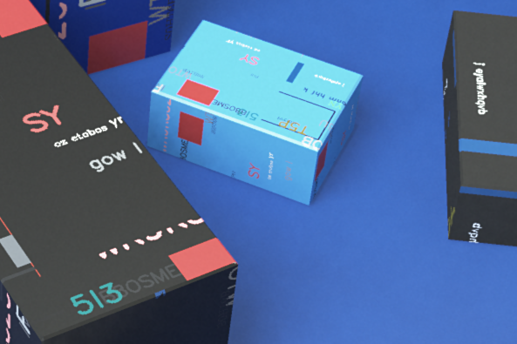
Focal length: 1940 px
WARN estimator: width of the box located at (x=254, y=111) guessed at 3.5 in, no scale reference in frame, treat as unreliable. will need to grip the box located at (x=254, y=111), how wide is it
2.8 in
